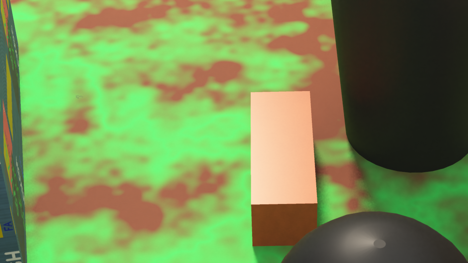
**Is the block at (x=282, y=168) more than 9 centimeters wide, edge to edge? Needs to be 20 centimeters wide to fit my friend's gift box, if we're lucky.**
nope

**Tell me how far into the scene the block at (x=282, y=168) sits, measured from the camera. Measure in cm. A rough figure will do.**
43

